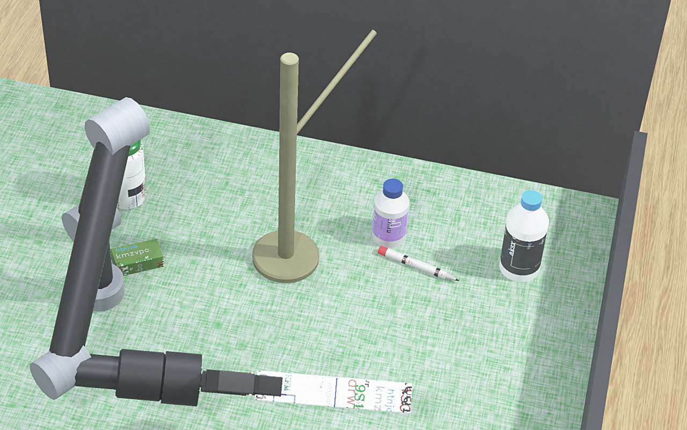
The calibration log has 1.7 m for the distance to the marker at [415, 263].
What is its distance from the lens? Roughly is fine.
1.7 m
